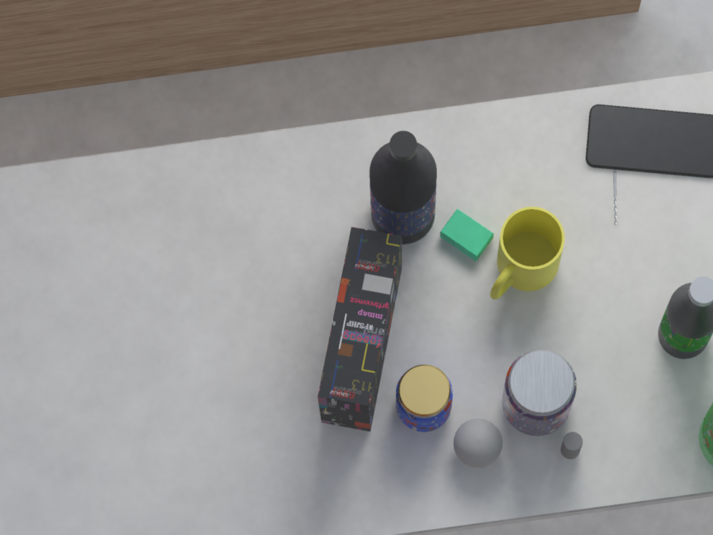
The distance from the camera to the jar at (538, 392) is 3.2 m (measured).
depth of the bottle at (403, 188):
3.17 m
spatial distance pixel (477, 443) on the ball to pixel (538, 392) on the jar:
0.11 m
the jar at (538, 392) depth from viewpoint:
3.2 m
